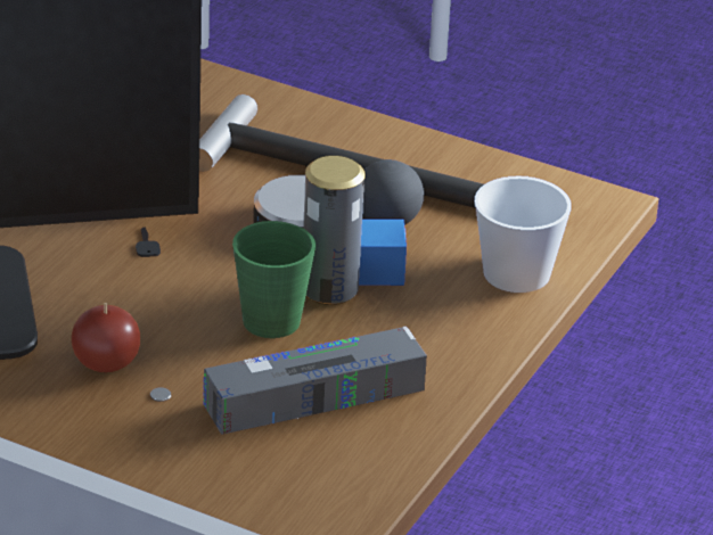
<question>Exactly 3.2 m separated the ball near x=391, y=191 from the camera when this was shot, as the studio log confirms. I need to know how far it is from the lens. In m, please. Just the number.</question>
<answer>3.2</answer>
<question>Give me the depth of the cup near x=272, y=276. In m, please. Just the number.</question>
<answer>3.01</answer>
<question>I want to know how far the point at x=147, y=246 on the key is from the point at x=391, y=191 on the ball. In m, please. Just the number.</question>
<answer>0.28</answer>
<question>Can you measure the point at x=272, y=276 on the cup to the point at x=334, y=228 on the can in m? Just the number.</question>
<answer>0.1</answer>
